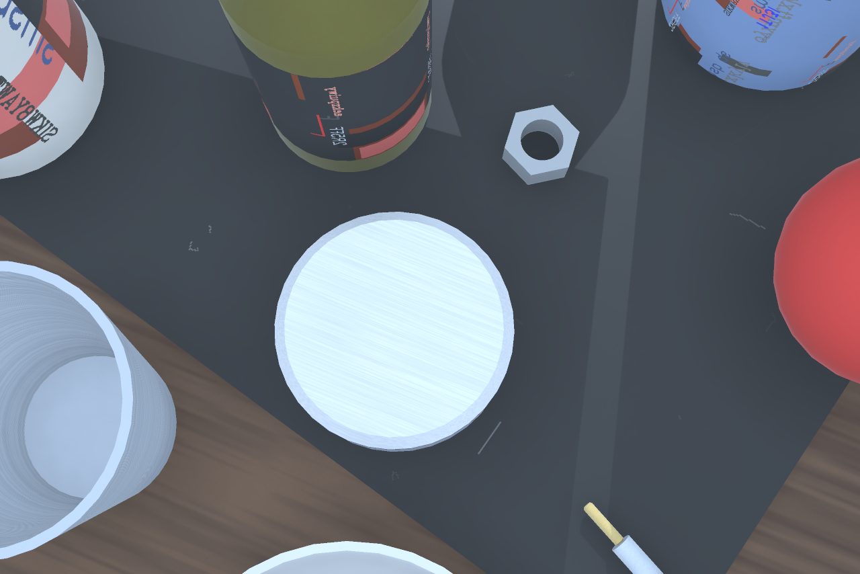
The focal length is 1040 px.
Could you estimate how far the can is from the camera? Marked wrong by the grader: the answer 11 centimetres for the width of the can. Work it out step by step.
True span ≈ 8.4 cm
Opposite edges: (287, 277), (501, 384)
Apparent span = √((501 − 287)² + (384 − 277)²) = 239 px
Depth = focal length × true span ÷ apparent span = 1040 × 8.4 ÷ 239 = 36.6 cm
